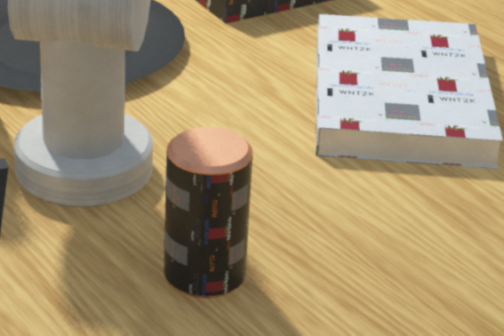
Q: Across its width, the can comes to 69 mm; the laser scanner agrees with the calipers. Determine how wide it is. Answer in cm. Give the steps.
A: True size ≈ 6.9 cm (given)
So the width is 6.9 cm.
